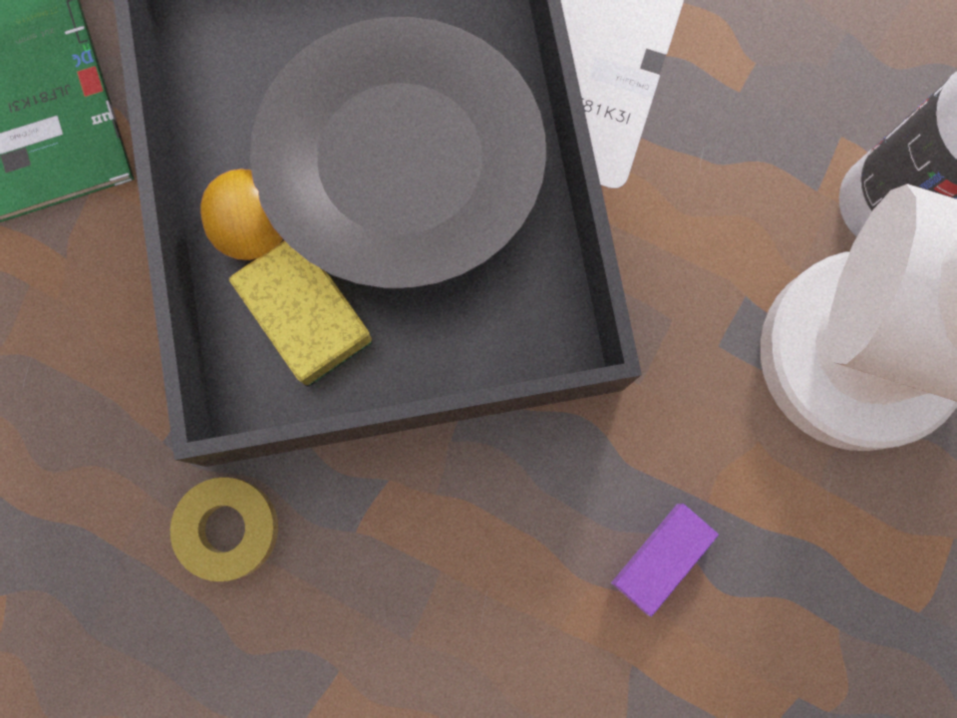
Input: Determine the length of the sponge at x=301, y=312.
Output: 3.6 inches
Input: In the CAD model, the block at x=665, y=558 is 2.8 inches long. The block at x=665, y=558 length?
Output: 2.8 inches
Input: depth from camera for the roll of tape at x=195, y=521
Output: 25.3 inches
